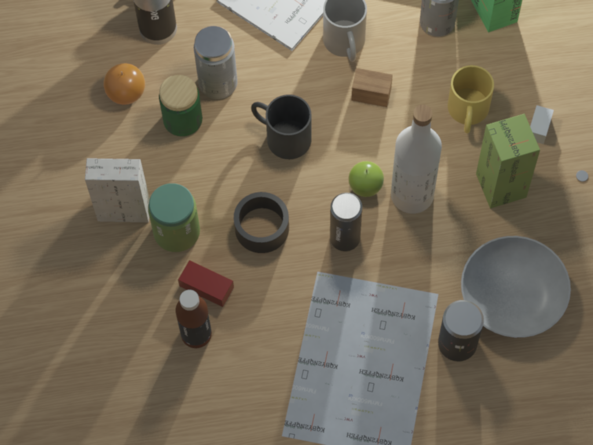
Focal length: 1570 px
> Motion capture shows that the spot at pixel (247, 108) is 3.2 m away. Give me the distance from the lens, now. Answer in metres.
3.2
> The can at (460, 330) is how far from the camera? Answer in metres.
2.85
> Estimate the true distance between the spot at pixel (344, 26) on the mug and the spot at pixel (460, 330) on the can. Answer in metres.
0.68
